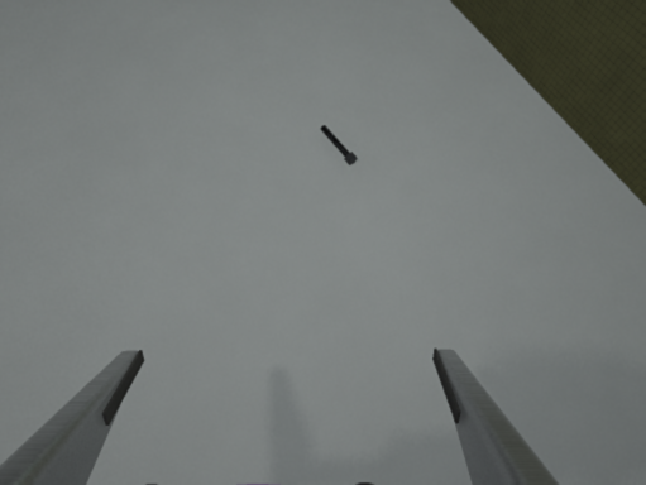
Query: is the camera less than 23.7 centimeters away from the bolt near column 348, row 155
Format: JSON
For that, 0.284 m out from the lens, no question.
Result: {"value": false}
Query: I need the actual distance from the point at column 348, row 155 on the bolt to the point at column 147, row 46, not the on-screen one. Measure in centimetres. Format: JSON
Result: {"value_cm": 20.3}
